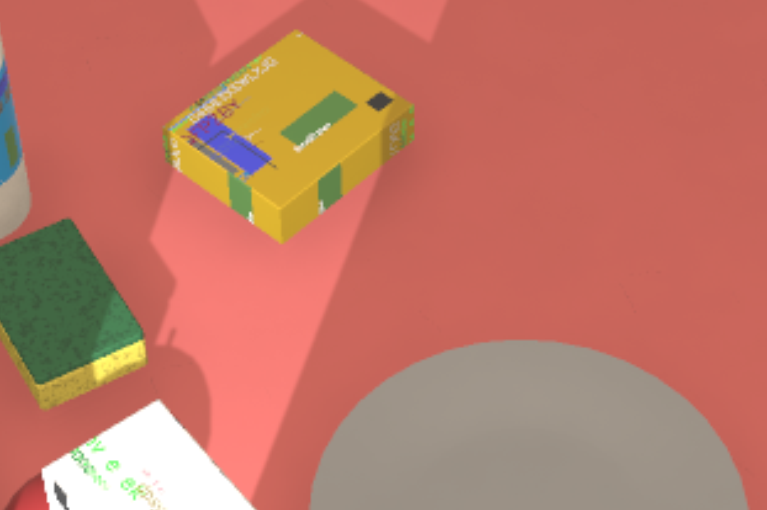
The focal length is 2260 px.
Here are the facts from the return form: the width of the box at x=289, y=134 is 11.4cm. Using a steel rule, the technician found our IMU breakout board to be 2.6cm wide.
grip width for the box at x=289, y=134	11.4cm
